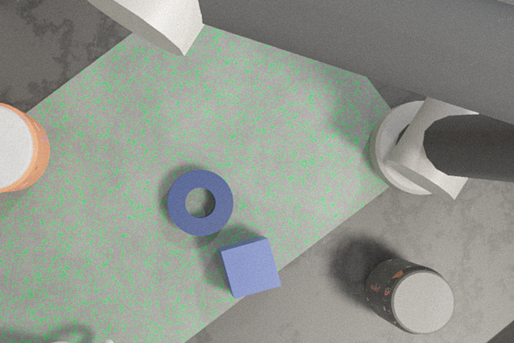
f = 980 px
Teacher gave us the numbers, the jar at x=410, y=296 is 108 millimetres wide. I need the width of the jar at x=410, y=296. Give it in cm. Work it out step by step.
Real size = 10.8 cm, as given
There's nothing to calculate: the width is 10.8 cm.
